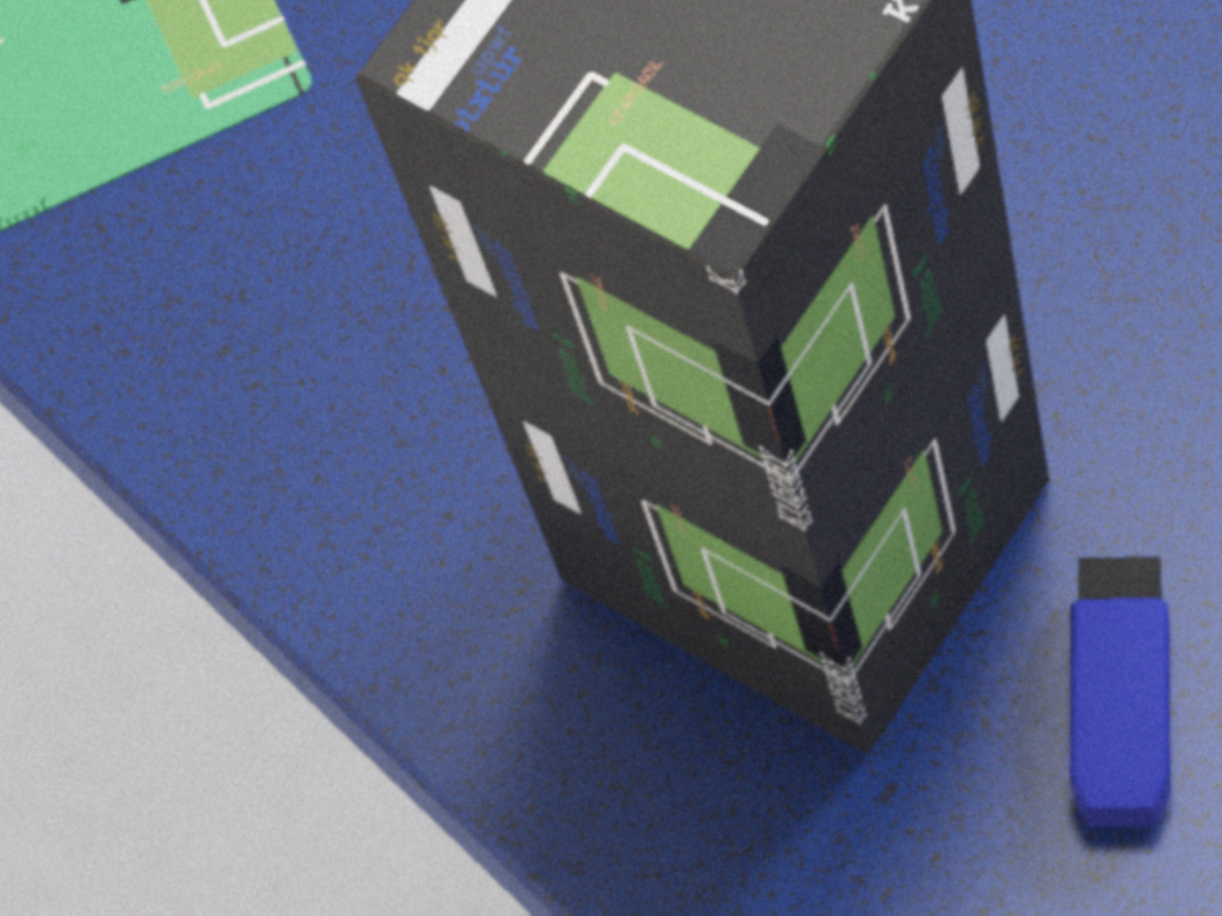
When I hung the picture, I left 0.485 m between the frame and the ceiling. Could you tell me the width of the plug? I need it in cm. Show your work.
Distance ~ 87.3 cm
Edge pixels: (1071, 691), (1170, 691)
Size in the image = 1170 - 1071 = 99 px
Focal length ~ 4610 px
Actual size = distance * size in the image / focal length = 87.3 * 99 / 4610 = 1.9 cm
